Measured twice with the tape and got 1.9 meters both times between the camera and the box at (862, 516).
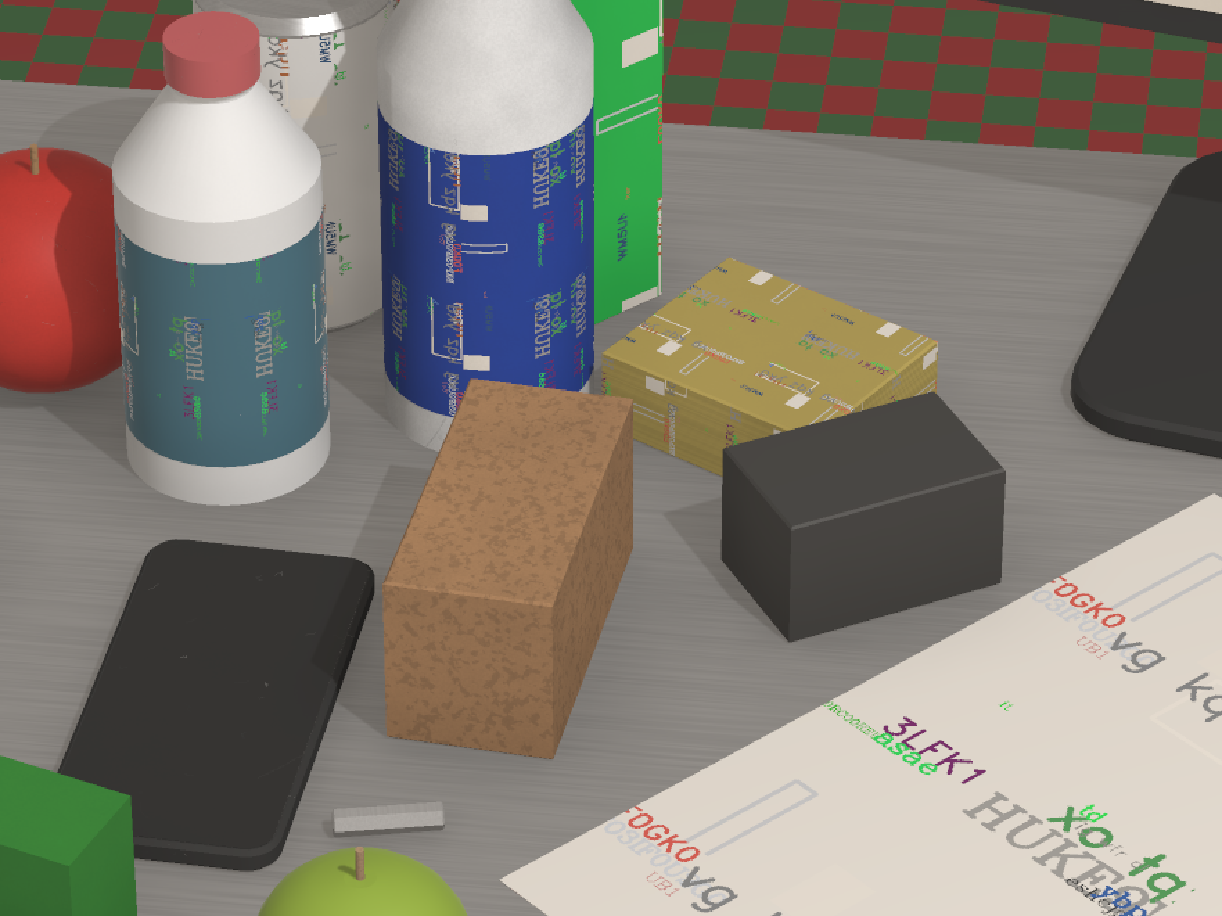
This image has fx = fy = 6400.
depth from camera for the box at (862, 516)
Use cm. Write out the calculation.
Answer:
Depth = 190.0 cm, as given
So the depth is 190.0 cm.
